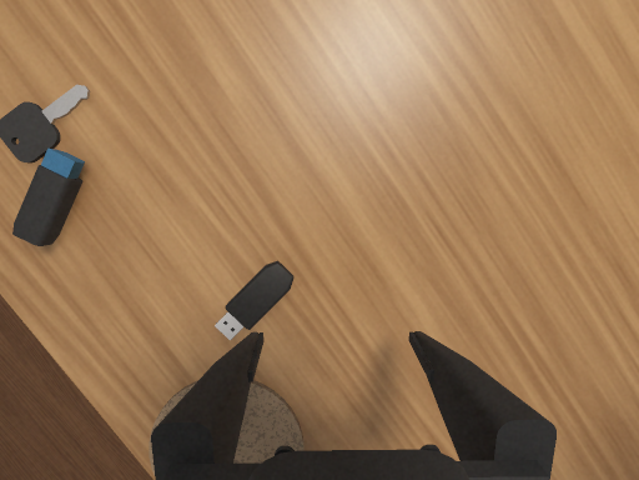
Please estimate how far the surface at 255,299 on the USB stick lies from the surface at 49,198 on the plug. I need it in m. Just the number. 0.115
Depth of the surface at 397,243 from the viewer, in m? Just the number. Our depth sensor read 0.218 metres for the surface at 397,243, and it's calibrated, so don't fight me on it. 0.218
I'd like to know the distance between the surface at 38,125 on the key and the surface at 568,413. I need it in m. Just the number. 0.346
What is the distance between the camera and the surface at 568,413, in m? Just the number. 0.231
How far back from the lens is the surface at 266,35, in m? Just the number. 0.204
